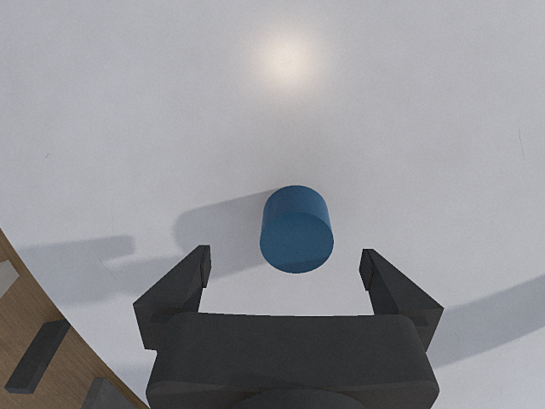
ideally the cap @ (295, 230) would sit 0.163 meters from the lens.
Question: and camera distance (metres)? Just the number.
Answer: 0.17

